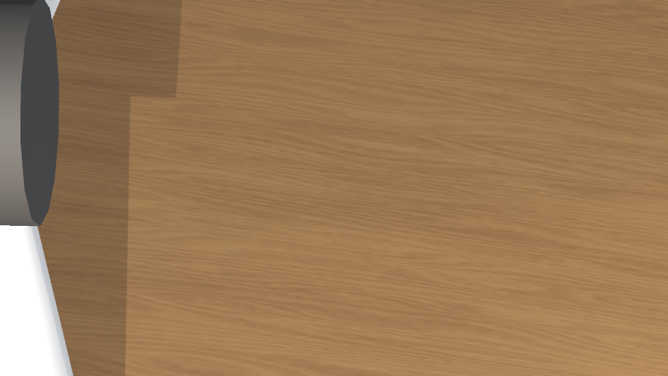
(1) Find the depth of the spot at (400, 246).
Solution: Roughly 130.6 cm.
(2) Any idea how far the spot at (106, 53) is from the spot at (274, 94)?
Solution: Roughly 13 cm.
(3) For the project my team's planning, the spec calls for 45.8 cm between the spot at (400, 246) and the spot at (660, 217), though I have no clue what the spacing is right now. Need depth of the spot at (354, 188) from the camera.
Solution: Roughly 132.3 cm.
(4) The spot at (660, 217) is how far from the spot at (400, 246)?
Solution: Roughly 18.7 cm.
